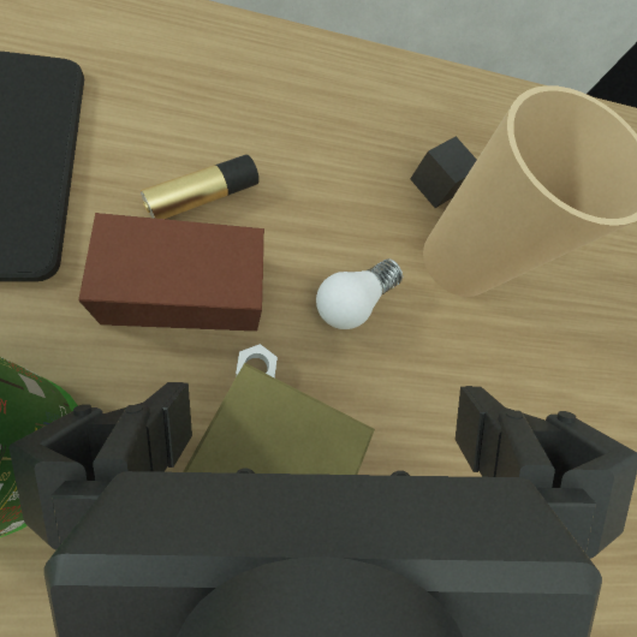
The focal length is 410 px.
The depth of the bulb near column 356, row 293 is 8.2 inches.
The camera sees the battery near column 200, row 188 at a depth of 8.9 inches.
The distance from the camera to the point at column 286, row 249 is 9.6 inches.
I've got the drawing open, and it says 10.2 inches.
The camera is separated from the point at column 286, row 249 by 10.2 inches.
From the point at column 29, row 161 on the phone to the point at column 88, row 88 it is 2.9 inches.
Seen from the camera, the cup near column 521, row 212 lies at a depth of 7.3 inches.
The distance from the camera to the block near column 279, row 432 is 6.4 inches.
